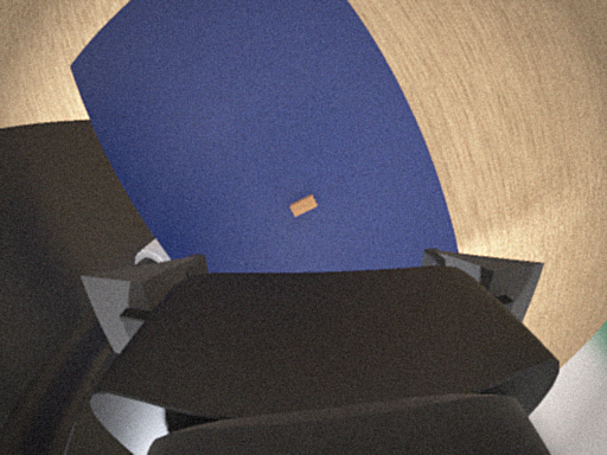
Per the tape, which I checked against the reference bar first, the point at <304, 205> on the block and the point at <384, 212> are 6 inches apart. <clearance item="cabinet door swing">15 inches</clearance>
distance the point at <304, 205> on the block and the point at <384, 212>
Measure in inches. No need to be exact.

6 inches.

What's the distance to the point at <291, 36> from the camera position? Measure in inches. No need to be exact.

13 inches.

